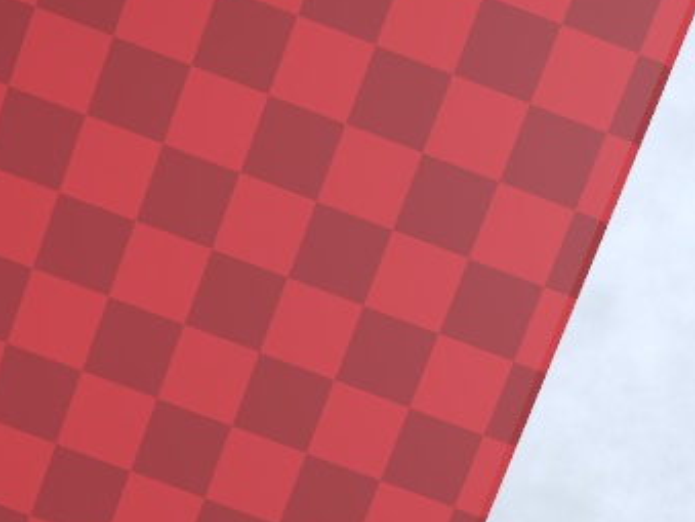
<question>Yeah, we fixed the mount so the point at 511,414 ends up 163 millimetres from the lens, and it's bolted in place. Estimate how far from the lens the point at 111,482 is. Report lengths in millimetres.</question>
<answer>159</answer>
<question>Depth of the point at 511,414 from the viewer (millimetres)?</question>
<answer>163</answer>
